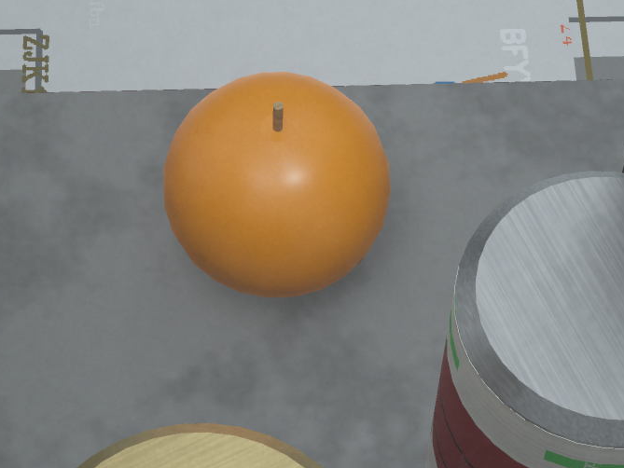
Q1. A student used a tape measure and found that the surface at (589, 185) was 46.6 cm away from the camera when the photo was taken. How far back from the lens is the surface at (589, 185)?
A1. 46.6 cm

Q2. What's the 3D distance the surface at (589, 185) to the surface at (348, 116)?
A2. about 10.9 cm

